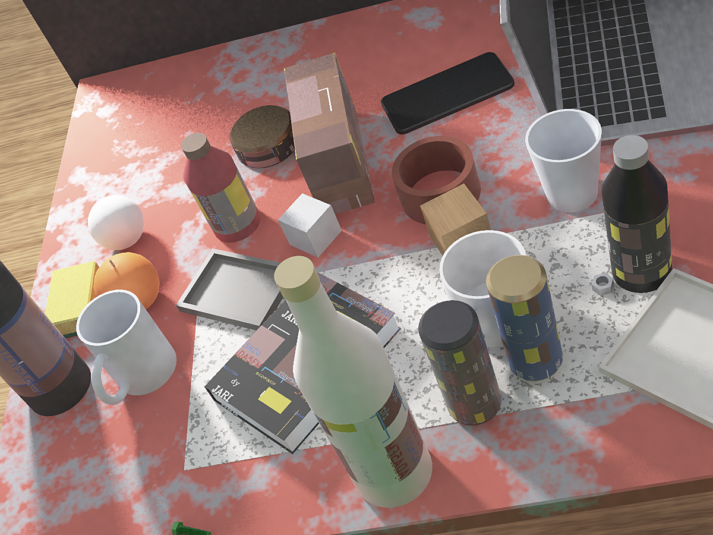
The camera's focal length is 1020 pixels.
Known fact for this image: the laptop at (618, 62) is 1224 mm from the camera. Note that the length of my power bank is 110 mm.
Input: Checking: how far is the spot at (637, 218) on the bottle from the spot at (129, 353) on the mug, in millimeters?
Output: 528 mm
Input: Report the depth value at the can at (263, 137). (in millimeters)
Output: 1278 mm
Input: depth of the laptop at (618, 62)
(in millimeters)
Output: 1224 mm
